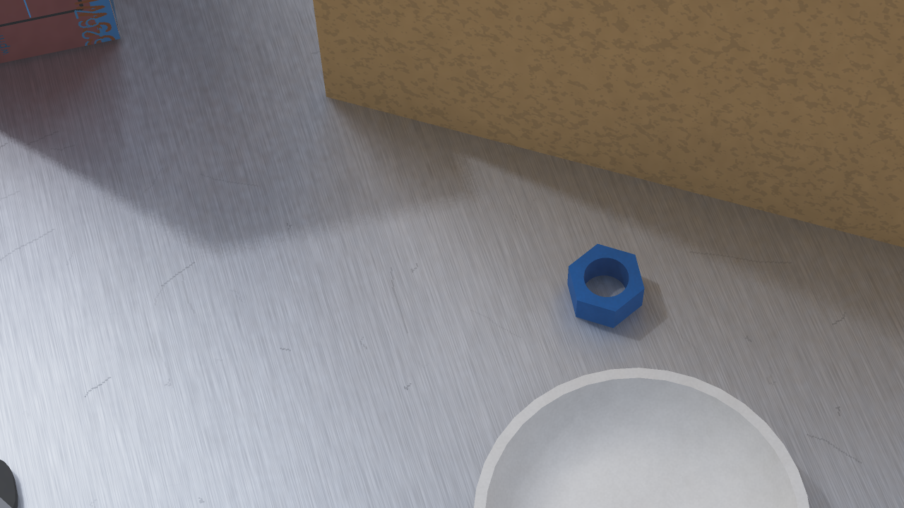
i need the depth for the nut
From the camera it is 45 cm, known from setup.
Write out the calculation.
Depth = 45.0 cm (as stated)
Answer: 45.0 cm
